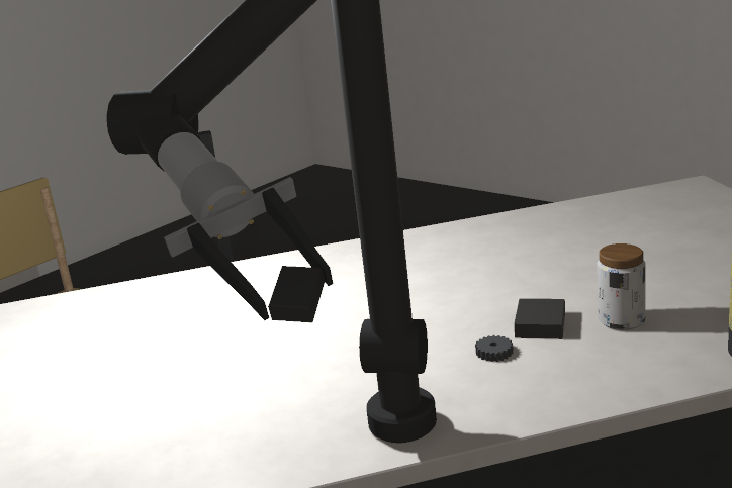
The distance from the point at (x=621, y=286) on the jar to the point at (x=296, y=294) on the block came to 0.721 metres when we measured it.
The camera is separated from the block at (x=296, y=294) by 0.738 metres.
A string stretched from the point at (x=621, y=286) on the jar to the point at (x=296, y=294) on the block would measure 0.721 metres.
